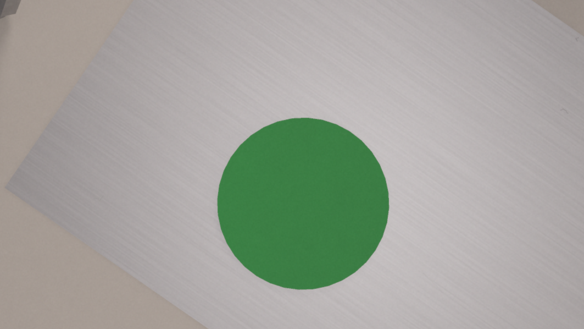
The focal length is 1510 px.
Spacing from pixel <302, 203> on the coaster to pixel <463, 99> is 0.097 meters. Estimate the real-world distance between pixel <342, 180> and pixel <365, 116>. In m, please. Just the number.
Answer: 0.034
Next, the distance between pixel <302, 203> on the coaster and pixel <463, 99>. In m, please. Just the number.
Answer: 0.097
